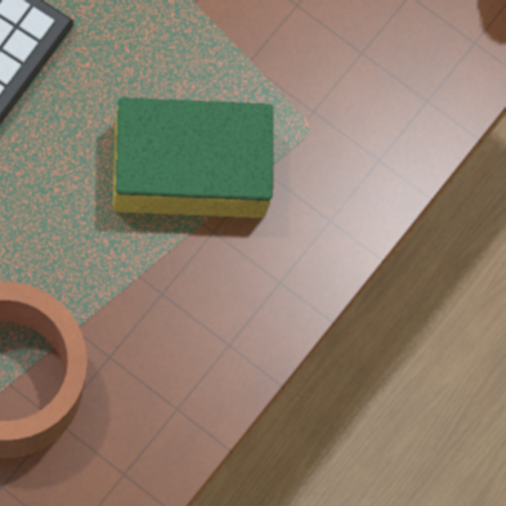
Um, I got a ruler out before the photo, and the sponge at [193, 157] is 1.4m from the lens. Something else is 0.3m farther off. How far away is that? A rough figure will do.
1.7m.

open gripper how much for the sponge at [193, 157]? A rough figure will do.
0.1m.

